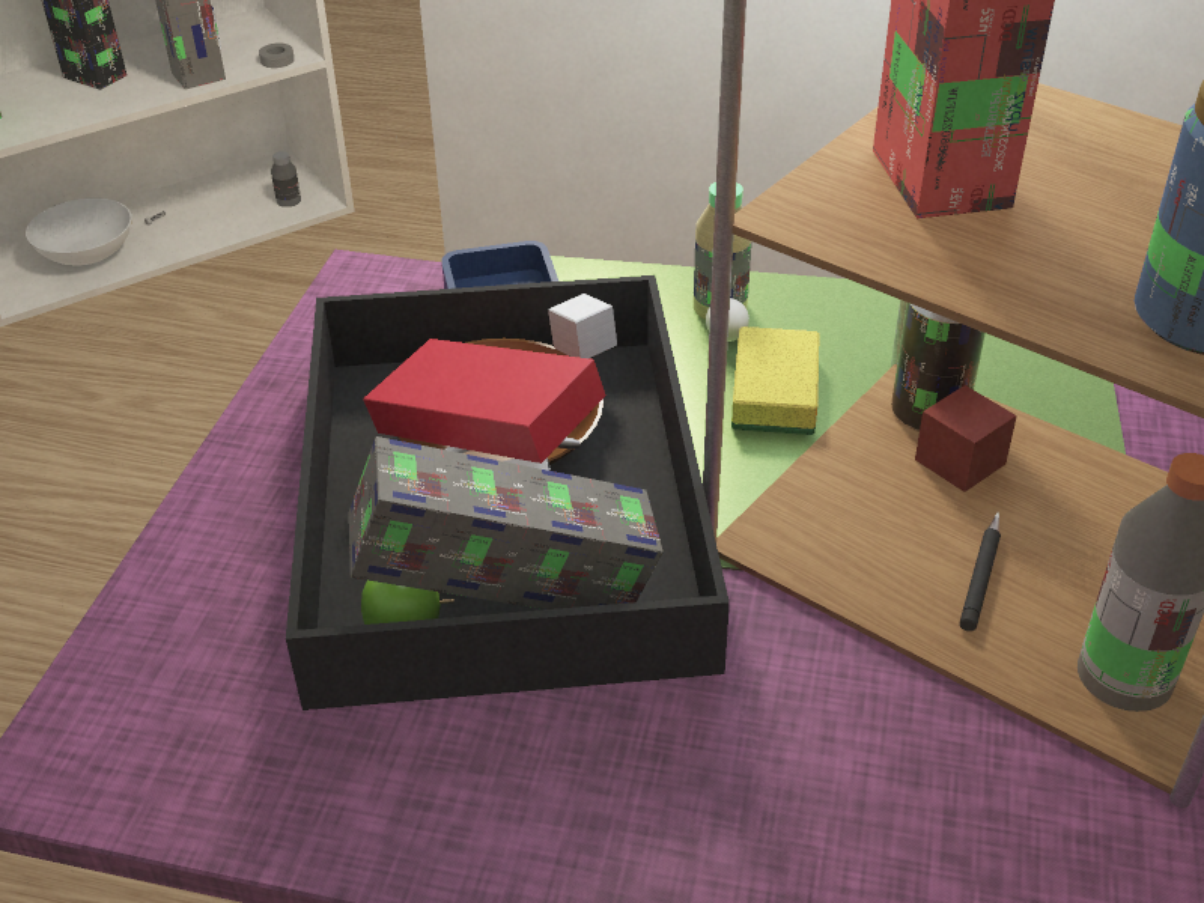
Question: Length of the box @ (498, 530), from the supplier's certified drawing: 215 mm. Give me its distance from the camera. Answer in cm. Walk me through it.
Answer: Real span ≈ 21.5 cm (given)
Edges: (350, 504), (655, 564)
Span in pixels = sqrt((655 - 350)^2 + (564 - 504)^2) = 311 px
Focal length ≈ 1430 px
Depth = focal length * real span / span in pixels = 1430 * 21.5 / 311 = 98.9 cm
